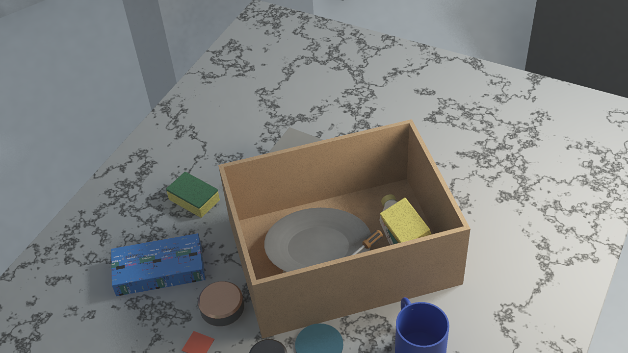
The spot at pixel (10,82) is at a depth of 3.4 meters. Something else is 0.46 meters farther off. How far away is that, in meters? 3.86 meters.
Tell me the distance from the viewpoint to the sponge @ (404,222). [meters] 1.59 meters.
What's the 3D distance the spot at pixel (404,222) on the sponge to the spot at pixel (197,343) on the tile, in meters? 0.45 meters.
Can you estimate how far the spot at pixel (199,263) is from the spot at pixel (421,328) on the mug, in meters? 0.45 meters.
